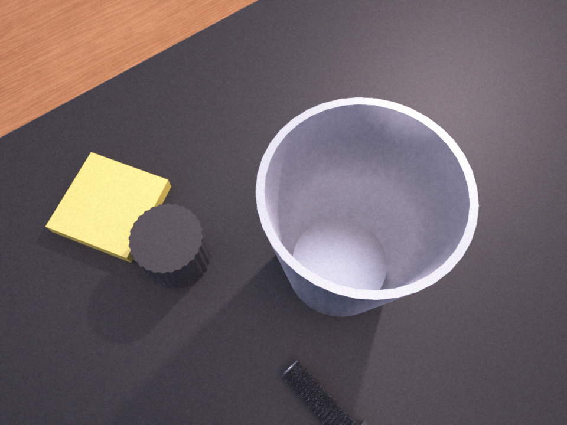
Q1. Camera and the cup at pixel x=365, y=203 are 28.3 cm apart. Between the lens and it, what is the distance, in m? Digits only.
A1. 0.283

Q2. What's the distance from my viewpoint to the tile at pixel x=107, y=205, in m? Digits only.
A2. 0.301

